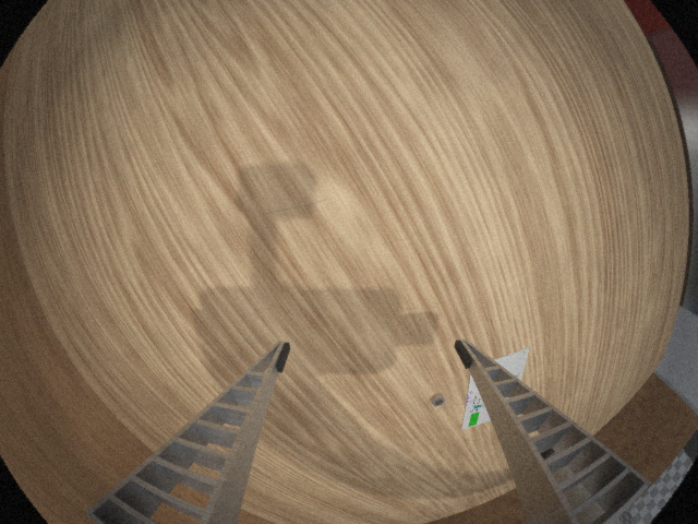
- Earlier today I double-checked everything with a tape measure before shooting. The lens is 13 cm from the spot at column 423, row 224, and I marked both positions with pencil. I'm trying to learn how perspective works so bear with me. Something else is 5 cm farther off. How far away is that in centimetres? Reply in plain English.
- That comes to 18 cm.
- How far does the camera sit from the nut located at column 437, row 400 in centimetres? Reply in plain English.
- The camera is 16.9 cm from the nut located at column 437, row 400.
